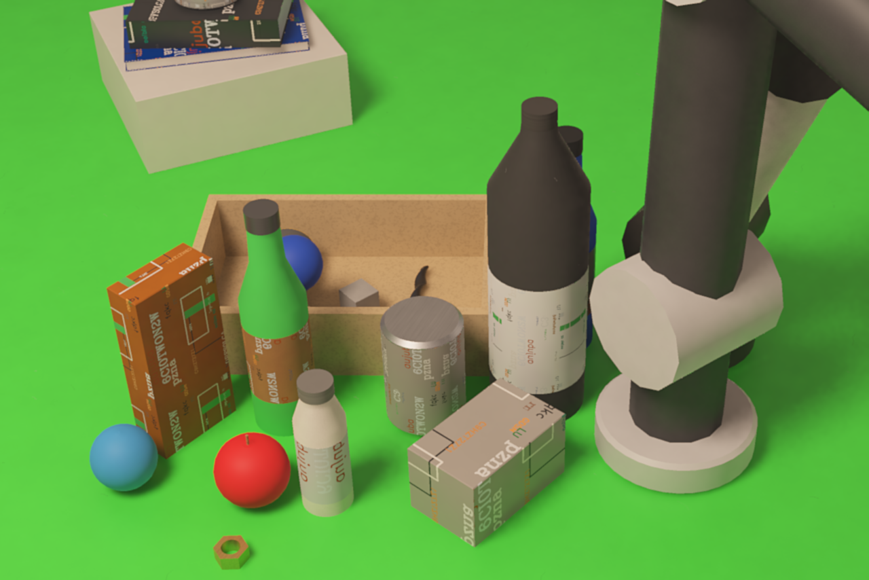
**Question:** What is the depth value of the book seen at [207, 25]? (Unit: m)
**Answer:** Approx. 1.69 m

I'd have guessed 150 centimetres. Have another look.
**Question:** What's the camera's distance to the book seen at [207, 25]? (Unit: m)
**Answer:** Approx. 1.69 m

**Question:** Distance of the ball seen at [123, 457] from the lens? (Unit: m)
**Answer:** Approx. 1.25 m

